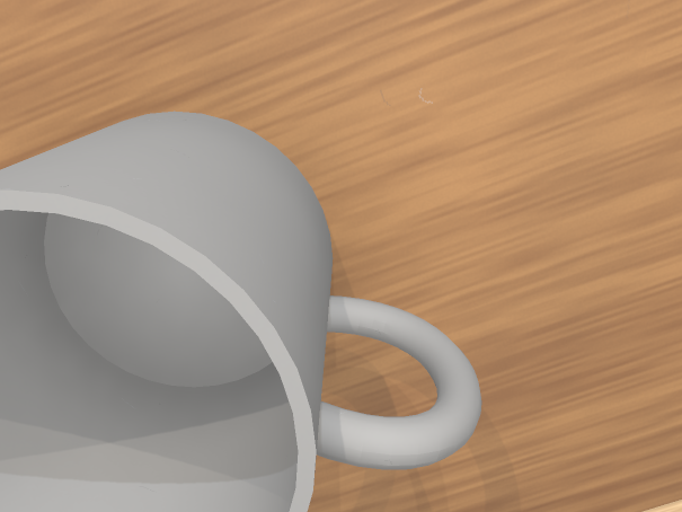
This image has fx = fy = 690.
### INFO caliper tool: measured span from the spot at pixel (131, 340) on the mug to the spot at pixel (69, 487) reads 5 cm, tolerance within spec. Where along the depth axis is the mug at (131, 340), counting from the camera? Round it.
19 cm

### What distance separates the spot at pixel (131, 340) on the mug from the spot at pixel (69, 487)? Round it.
5 cm

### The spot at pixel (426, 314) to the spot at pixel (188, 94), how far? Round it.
8 cm

